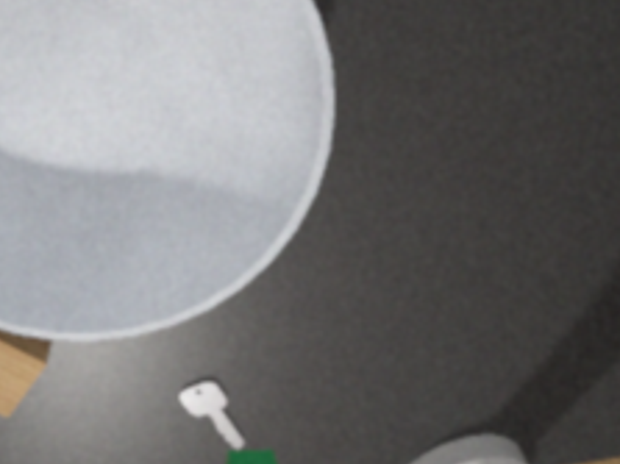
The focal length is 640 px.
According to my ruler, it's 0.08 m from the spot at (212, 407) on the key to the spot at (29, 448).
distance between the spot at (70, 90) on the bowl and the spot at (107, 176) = 0.03 m
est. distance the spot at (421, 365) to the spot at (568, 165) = 0.09 m
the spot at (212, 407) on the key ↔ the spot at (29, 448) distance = 0.08 m
